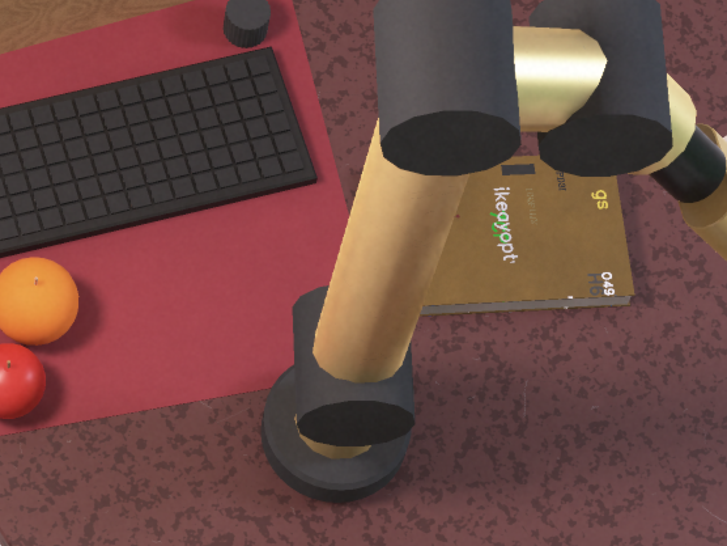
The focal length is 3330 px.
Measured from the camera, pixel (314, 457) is 2.65 metres away.
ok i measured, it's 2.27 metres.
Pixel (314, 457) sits 2.27 metres from the camera.
